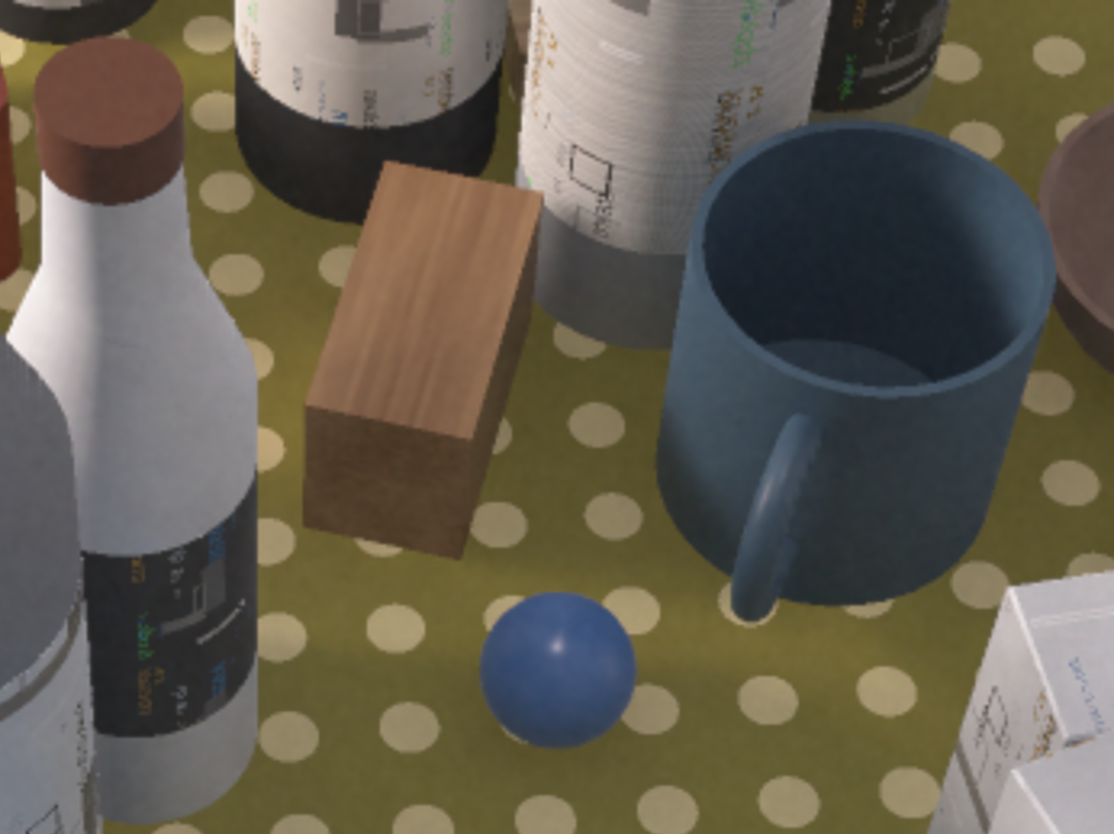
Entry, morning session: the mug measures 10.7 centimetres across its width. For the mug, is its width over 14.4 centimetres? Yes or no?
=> no
